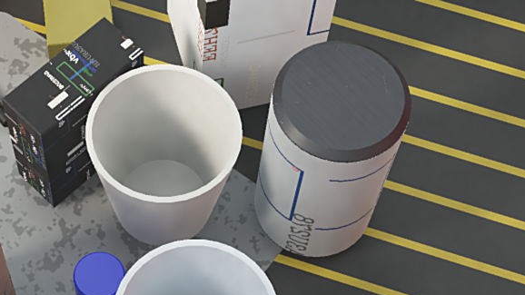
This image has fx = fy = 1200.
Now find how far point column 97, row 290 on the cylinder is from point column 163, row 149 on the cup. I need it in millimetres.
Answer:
about 113 millimeters
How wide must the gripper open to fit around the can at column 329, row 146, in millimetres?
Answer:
about 64 millimeters
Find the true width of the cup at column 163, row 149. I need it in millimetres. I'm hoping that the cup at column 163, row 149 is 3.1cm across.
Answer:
about 78 millimeters
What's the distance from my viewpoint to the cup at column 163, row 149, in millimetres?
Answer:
about 675 millimeters
